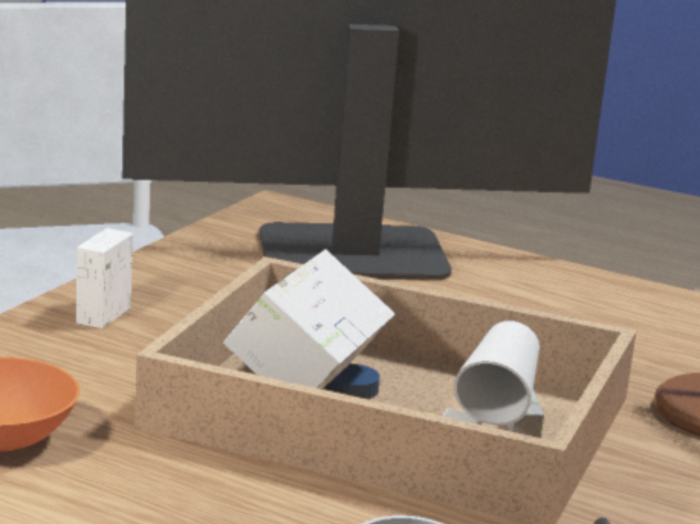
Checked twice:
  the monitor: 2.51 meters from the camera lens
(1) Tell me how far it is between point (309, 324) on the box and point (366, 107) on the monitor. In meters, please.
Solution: Straight line: 0.62 meters.
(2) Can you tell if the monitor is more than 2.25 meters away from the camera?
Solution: Yes
